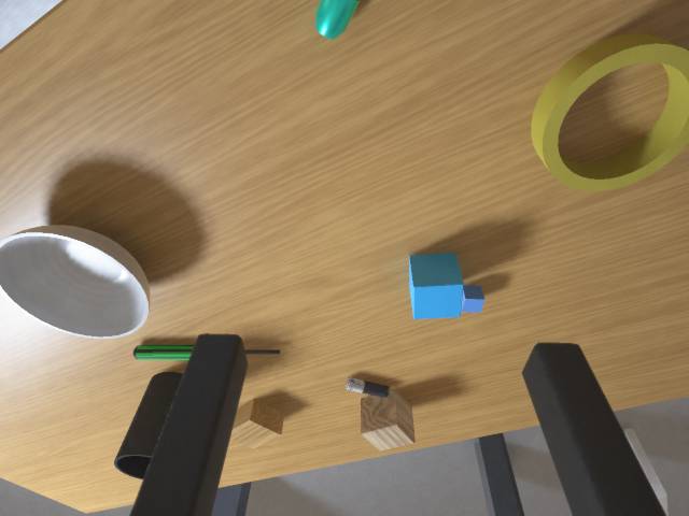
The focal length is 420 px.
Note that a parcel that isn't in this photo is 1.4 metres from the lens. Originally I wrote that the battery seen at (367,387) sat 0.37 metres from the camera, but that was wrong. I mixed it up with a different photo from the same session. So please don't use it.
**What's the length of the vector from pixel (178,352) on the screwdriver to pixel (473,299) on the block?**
0.312 metres

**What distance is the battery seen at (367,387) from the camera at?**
0.485 metres

